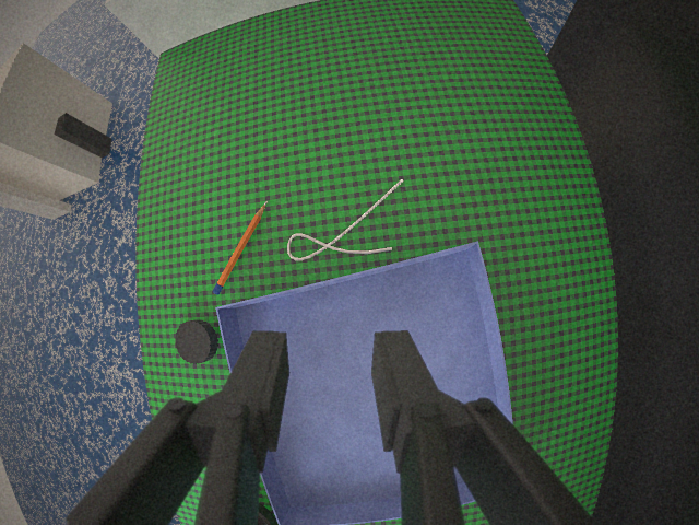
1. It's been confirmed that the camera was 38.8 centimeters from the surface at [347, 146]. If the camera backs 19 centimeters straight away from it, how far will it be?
57.8 centimeters
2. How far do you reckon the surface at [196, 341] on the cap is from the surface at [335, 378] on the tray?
18.4 centimeters
